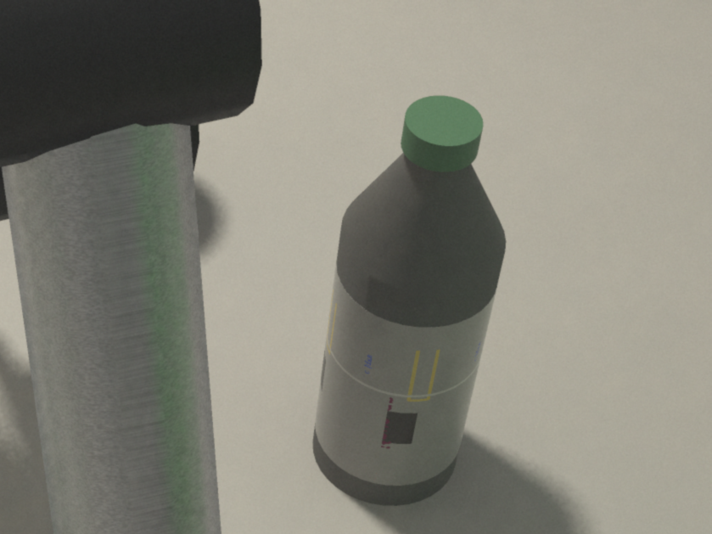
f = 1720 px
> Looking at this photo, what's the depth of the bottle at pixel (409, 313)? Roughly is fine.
69 centimeters
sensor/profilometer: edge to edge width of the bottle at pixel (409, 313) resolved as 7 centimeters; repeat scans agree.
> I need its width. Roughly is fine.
7 centimeters
